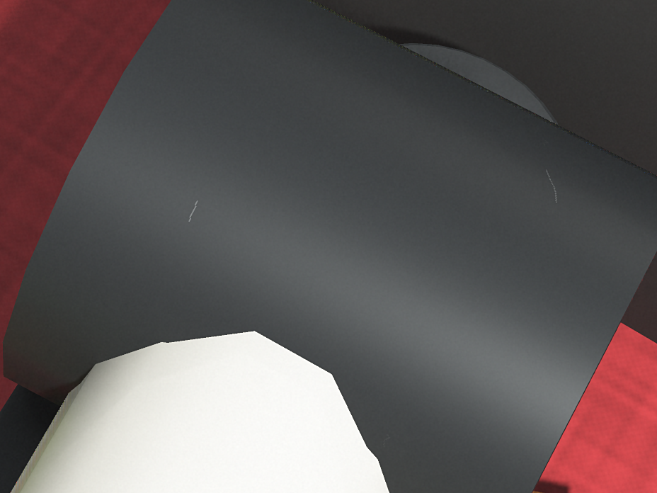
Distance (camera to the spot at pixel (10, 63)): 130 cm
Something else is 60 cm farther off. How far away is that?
190 cm
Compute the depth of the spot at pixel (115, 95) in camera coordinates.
80 cm
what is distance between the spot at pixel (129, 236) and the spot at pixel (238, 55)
5 cm
